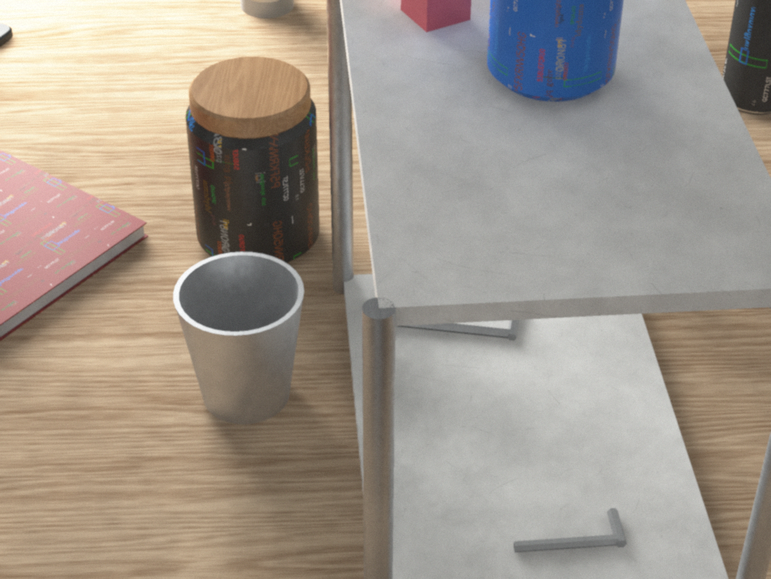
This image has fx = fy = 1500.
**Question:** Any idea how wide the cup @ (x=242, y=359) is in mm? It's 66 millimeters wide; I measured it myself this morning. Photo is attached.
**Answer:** 66 mm.

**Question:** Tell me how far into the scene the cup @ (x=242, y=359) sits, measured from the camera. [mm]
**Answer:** Approx. 842 mm.

